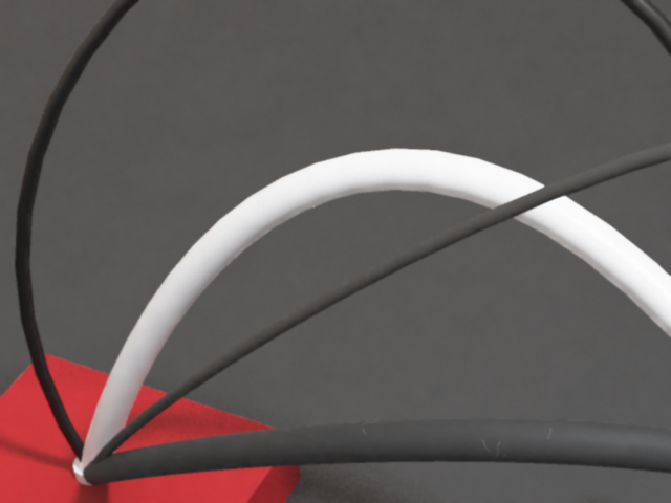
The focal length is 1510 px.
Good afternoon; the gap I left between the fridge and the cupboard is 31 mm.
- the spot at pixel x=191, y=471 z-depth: 441 mm
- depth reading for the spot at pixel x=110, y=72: 845 mm
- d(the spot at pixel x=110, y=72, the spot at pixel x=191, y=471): 444 mm
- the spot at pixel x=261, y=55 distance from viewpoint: 849 mm
